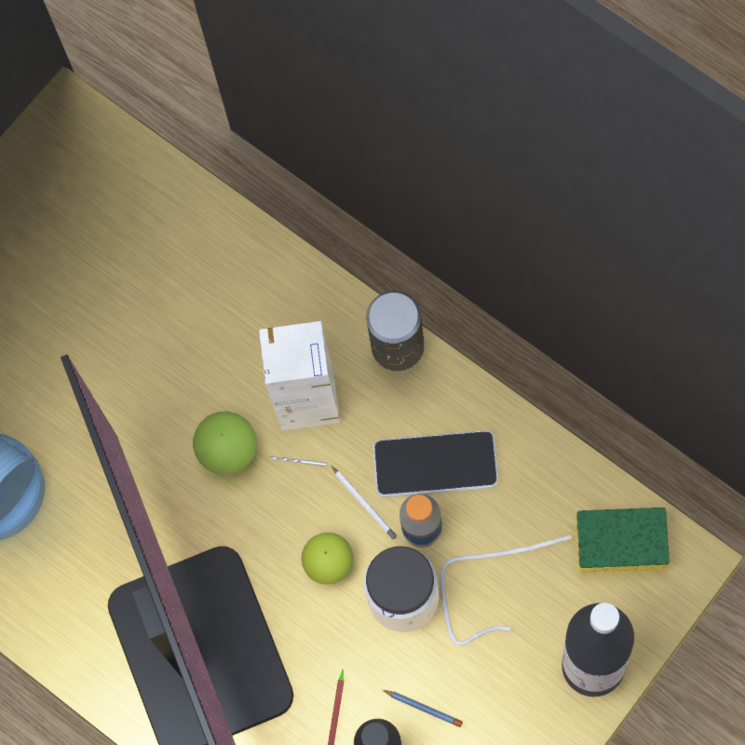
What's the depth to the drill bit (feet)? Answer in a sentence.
The camera sees the drill bit at a depth of 8.9ft.
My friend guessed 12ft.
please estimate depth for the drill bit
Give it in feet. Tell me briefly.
The drill bit sits 8.9ft from the camera.
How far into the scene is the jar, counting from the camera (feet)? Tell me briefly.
Along the camera's viewing axis, the jar is 8.4ft out.
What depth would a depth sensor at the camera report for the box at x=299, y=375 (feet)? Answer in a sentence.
Relative to the camera, the box at x=299, y=375 sits at a depth of 8.4ft.
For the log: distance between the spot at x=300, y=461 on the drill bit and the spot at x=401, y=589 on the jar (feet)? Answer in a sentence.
Taking depth into account, the spot at x=300, y=461 on the drill bit and the spot at x=401, y=589 on the jar are 0.8ft apart.
